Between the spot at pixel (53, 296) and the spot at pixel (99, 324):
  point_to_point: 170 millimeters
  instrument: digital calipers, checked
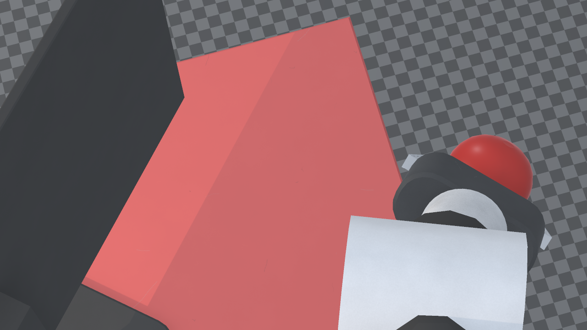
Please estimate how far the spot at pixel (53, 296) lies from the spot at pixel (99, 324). 170 millimeters
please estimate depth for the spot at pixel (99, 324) 1741 millimeters
